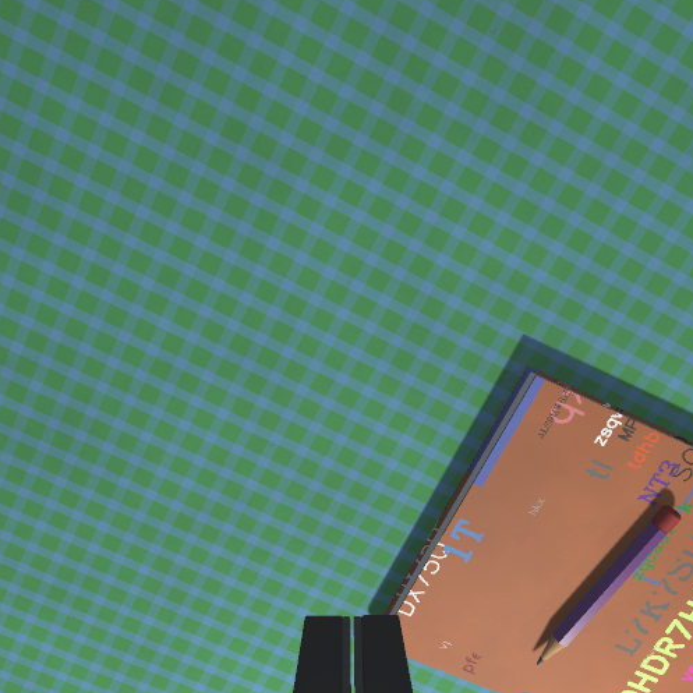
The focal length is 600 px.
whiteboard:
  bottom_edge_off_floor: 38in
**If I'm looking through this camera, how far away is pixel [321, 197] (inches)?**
8.7

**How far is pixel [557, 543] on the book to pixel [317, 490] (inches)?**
4

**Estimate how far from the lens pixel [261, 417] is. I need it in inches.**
9.7

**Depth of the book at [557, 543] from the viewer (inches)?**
9.9

